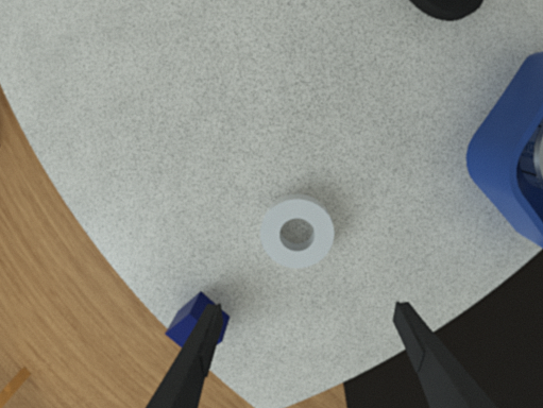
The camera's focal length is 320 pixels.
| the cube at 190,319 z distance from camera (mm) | 289 |
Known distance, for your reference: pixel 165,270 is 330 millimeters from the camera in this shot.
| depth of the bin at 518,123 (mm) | 205 |
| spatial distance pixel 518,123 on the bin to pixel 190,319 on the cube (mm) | 350 |
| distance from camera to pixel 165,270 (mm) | 330 |
